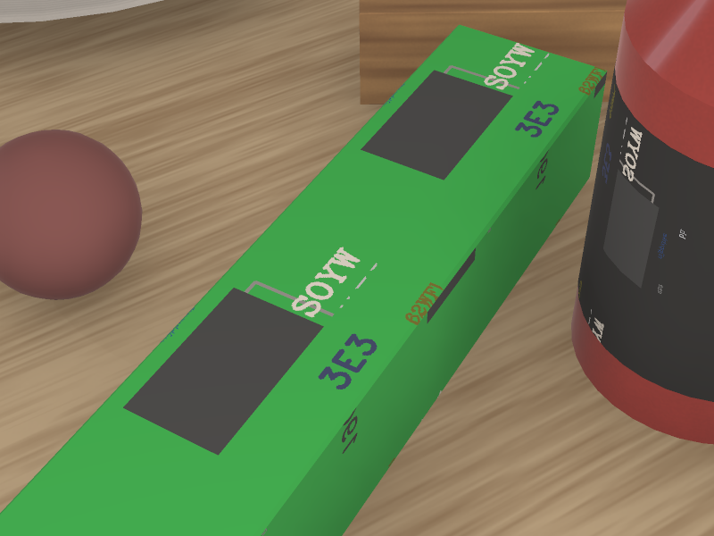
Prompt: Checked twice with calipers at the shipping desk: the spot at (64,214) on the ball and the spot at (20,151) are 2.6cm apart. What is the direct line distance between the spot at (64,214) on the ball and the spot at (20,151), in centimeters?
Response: 2.6cm.

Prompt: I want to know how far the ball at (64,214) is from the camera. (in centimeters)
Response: 36.6cm.

